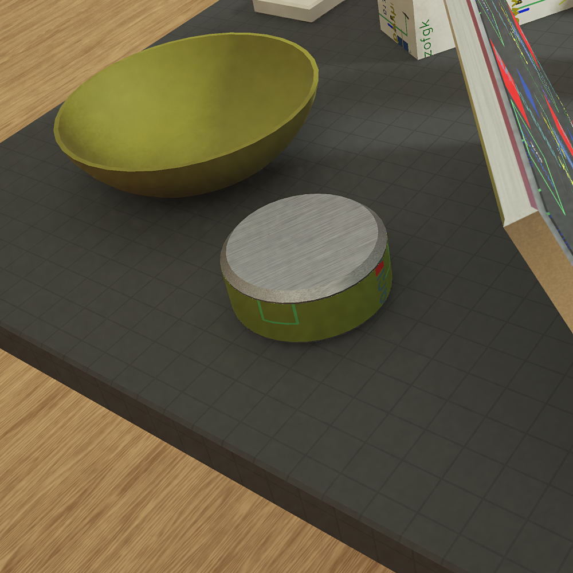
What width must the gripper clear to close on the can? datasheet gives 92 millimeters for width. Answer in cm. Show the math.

Real size = 9.2 cm, as given
No estimate is needed, so the answer is 9.2 cm.
